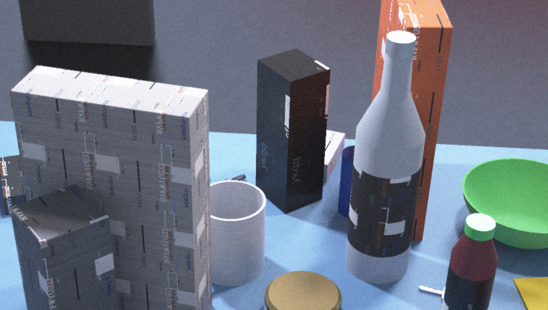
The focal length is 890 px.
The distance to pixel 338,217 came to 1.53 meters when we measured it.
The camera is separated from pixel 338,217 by 1.53 meters.
